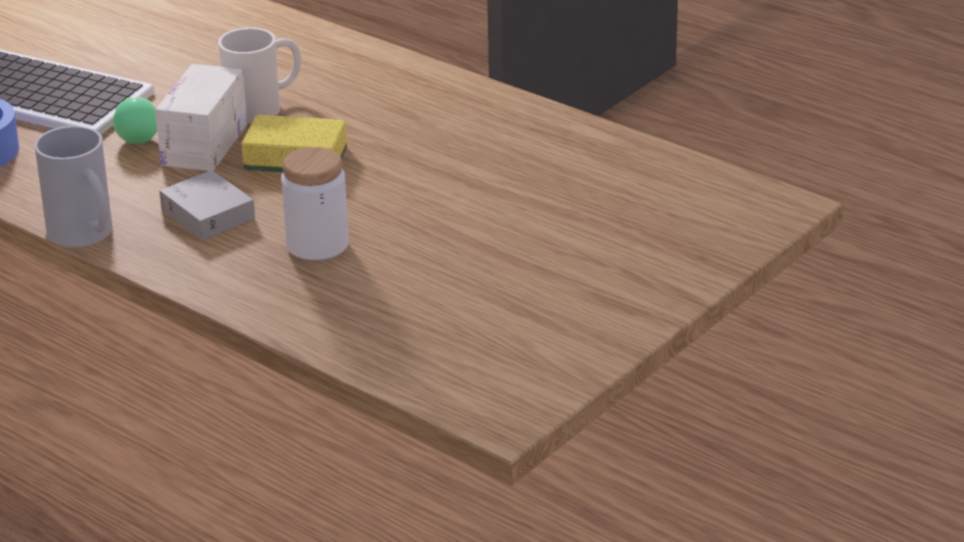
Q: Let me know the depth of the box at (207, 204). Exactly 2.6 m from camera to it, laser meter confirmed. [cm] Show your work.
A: Depth ≈ 260.0 cm (from the question)
There's nothing to calculate: the depth is 260.0 cm.
